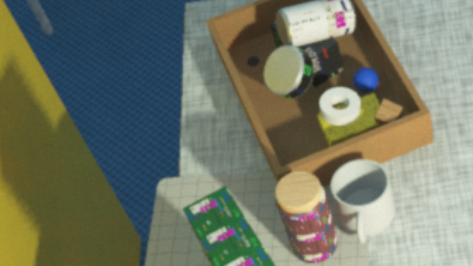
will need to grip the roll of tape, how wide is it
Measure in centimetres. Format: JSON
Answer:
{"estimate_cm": 6}
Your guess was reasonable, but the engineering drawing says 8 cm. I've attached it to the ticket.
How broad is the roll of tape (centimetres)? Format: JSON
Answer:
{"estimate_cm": 8}
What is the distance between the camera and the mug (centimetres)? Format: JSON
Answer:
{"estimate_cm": 203}
